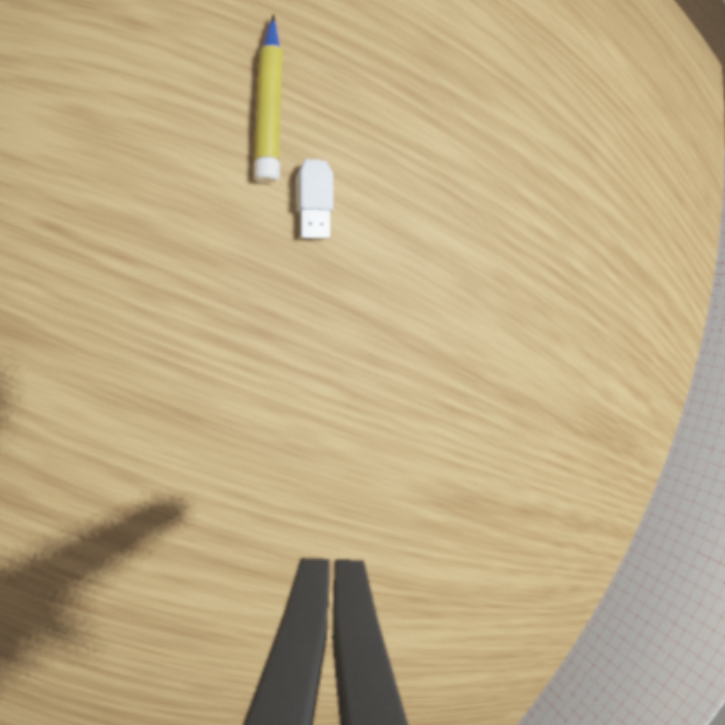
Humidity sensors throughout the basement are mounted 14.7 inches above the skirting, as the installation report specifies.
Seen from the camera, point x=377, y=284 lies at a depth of 7.9 inches.
